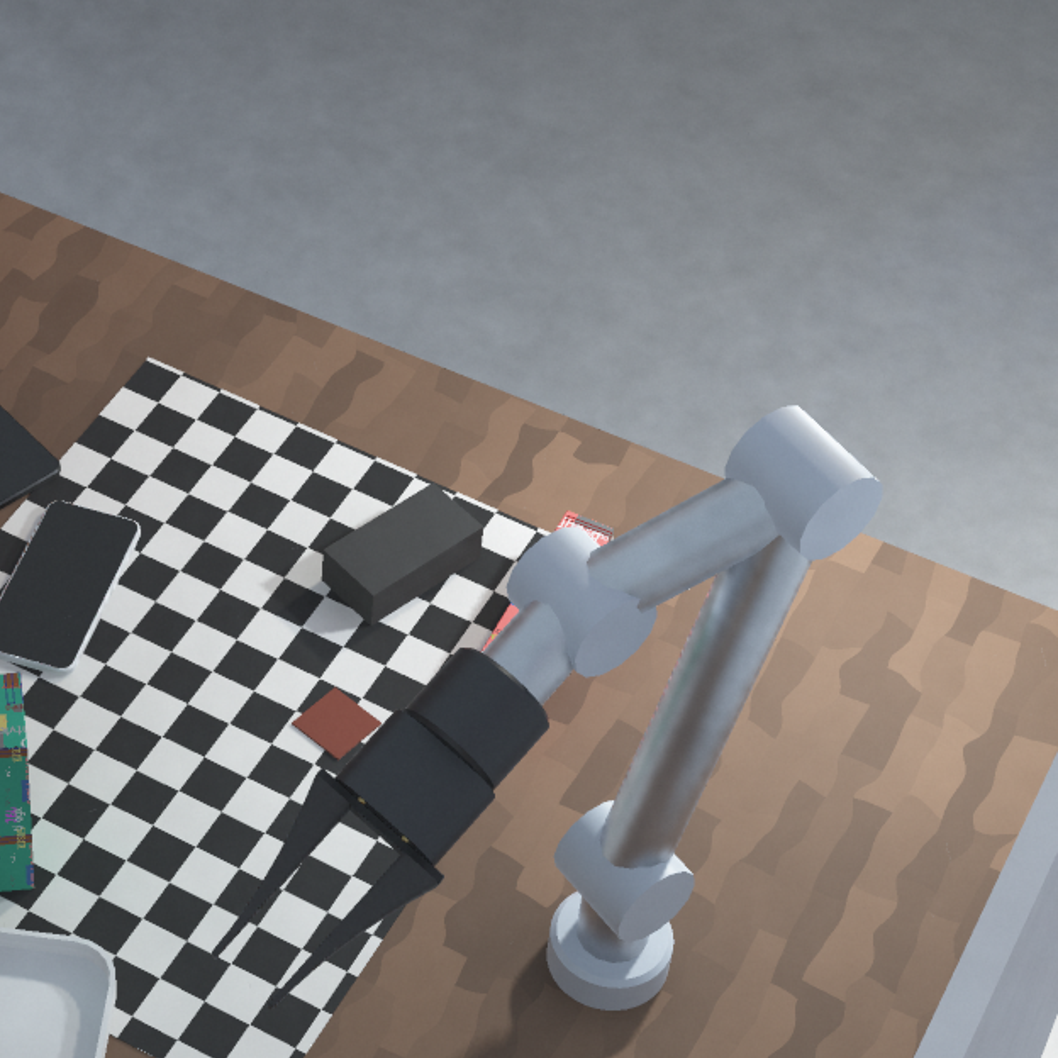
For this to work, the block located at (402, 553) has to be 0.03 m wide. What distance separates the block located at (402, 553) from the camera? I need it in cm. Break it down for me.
Physical size ≈ 6.6 cm
Opposite edges: (379, 516), (426, 591)
Apparent size = √((426 - 379)² + (591 - 516)²) = 89 px
Focal length ≈ 3170 px
Depth = focal length · physical size / apparent size = 3170 · 6.6 / 89 = 235.1 cm
